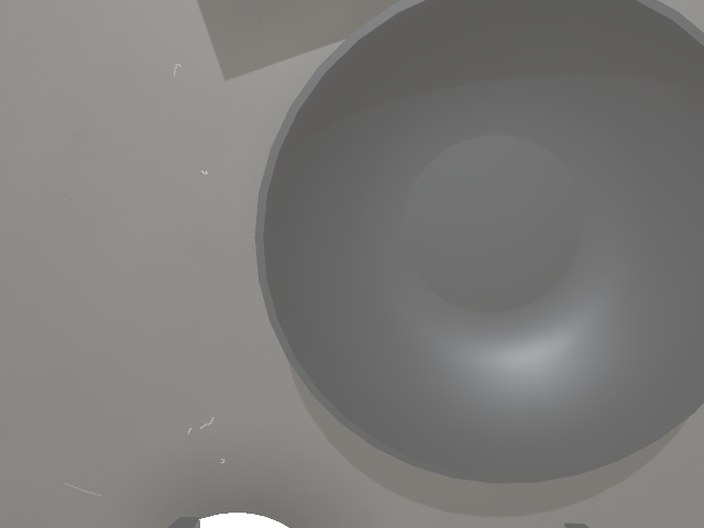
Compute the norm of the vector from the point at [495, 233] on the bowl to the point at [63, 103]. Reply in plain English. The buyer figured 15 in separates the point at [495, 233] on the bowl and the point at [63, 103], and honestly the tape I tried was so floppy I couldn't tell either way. Roughly 7 in.
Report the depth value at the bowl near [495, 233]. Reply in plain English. It's about 11 in away.
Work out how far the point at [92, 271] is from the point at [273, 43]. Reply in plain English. The distance is about 5 in.
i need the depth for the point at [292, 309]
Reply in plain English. Roughly 10 in from the viewpoint.
